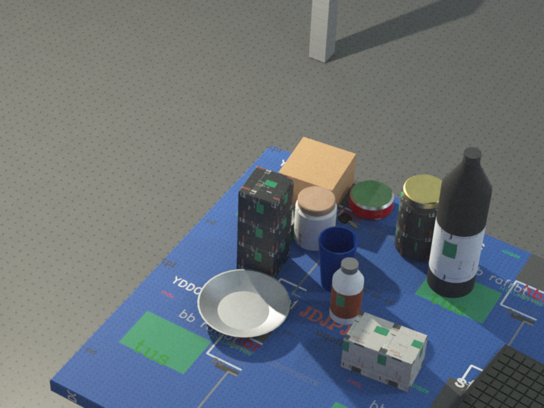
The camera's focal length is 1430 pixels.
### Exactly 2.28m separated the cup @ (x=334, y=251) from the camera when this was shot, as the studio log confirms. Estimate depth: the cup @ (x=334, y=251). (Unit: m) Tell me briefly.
2.28m, going by the figure you gave.

